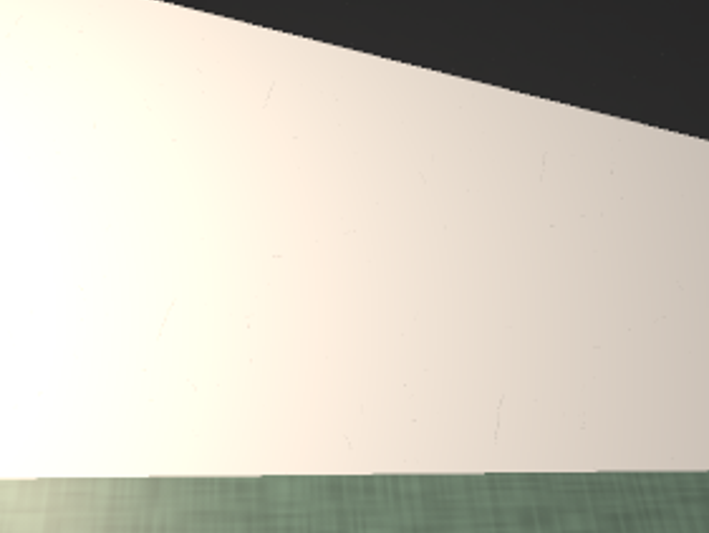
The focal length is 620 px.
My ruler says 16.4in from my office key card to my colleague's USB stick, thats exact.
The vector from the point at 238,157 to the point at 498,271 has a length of 8.6in.
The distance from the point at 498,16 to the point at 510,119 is 68.7in.
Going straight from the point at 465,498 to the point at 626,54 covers 81.2in.
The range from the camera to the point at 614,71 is 82.4in.
